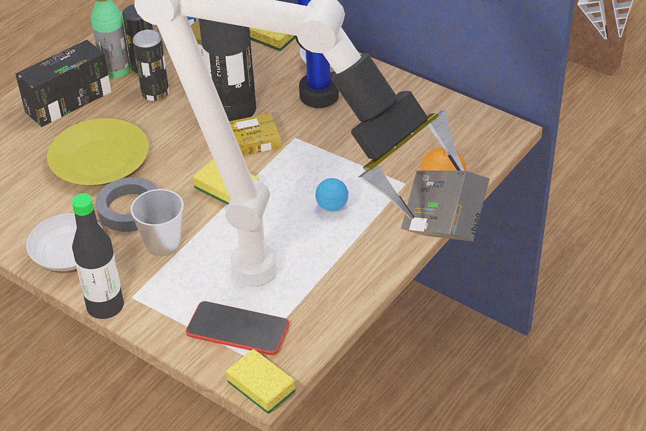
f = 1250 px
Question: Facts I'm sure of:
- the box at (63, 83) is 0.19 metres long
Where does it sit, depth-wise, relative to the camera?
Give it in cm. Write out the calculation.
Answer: Real size ≈ 19.0 cm (your figure)
Opposite edges: (23, 102), (105, 63)
Size in pixels = √((105 - 23)² + (102 - 63)²) = 91 px
Distance = focal length · real size / size in pixels = 1250 · 19.0 / 91 = 261.0 cm
